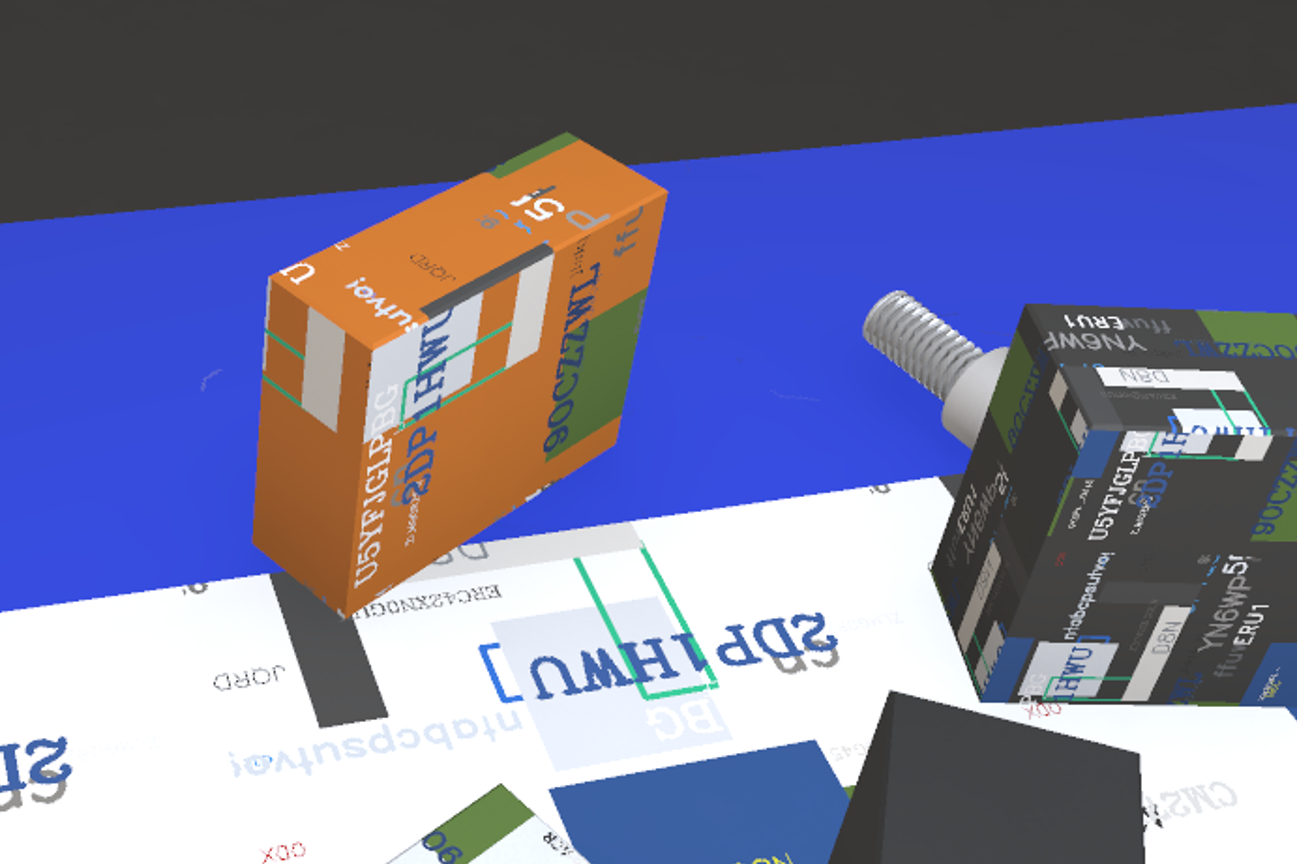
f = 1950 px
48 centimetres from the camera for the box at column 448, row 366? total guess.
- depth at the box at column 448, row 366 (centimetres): 38.4
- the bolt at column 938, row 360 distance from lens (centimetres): 47.1
